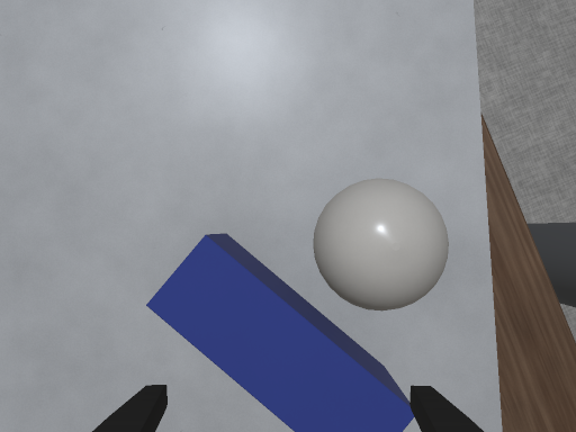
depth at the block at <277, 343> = 17.8 centimeters
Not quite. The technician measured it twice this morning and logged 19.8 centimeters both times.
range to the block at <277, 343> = 19.8 centimeters
